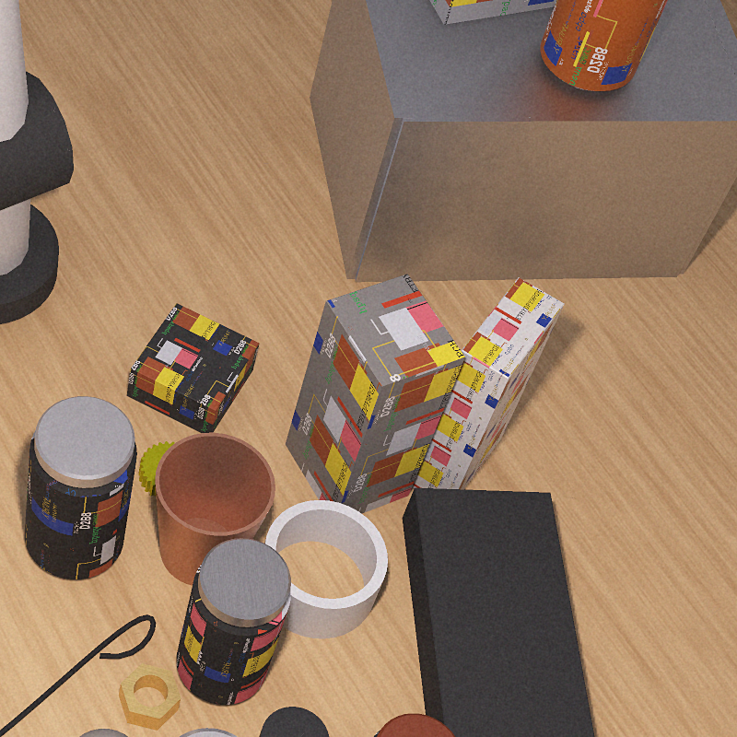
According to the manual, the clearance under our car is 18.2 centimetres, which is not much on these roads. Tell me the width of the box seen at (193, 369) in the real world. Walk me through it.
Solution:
Depth: about 135.2 cm
Edges: (147, 346), (238, 392)
Apparent size = sqrt((238 - 147)^2 + (392 - 346)^2) = 102 px
Focal length: about 1680 px
Real size = depth * apparent size / focal length = 135.2 * 102 / 1680 = 8.2 cm
